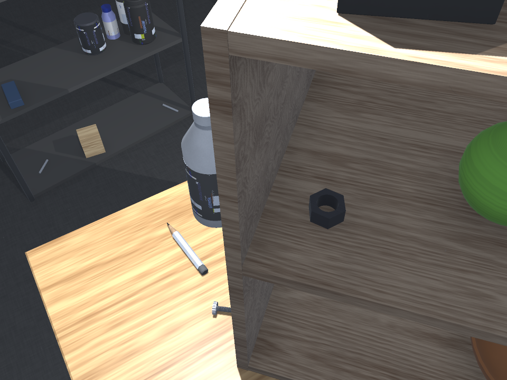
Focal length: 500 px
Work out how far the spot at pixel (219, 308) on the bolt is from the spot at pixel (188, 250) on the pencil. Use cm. 8.5 centimeters
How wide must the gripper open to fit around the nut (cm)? 2.7 centimeters
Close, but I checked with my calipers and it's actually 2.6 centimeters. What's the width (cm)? 2.6 centimeters
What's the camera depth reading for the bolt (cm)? 53.3 centimeters
